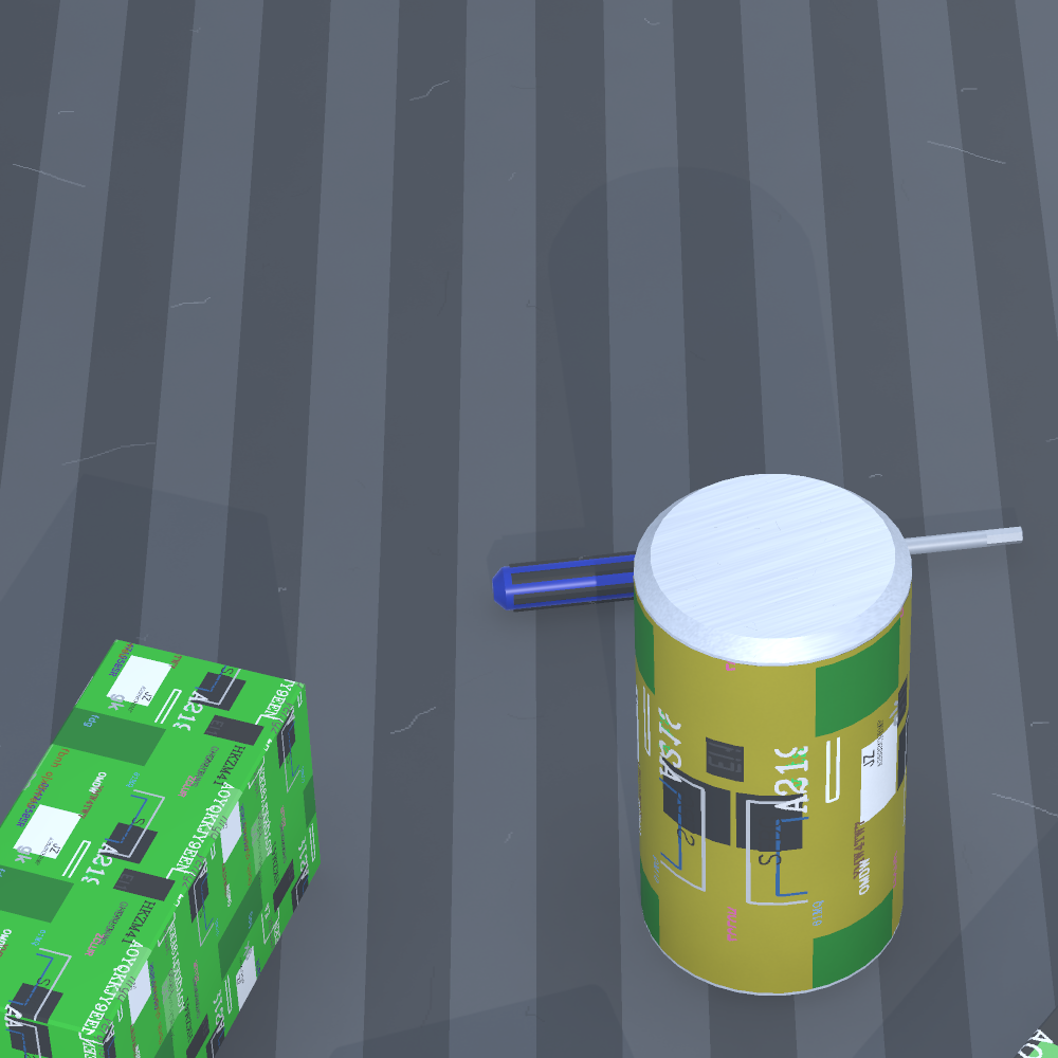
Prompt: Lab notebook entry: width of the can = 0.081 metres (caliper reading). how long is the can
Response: 0.165 metres

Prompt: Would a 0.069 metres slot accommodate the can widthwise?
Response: no

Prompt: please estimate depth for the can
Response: 1.413 metres

